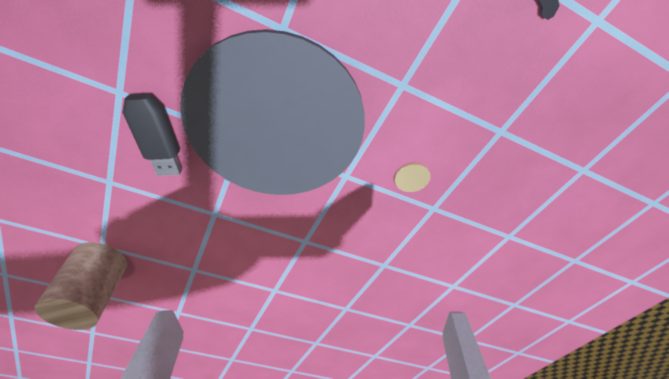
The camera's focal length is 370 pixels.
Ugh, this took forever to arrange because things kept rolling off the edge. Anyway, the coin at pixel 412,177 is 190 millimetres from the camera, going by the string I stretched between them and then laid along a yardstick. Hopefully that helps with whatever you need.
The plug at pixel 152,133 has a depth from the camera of 163 millimetres.
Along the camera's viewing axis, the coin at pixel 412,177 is 190 millimetres out.
